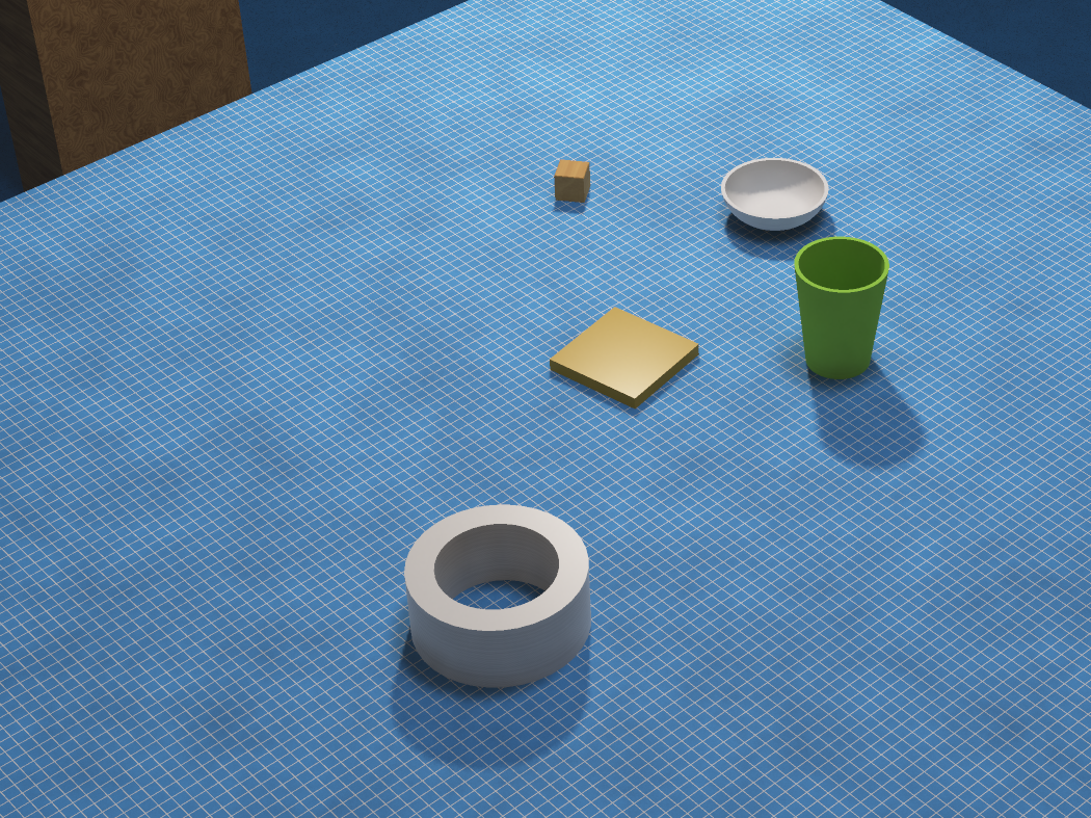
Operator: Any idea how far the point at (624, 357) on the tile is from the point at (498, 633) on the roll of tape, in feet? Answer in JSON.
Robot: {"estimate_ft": 1}
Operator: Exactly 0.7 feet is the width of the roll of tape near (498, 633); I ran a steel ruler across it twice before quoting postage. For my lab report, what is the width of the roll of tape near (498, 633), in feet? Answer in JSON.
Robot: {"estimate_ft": 0.7}
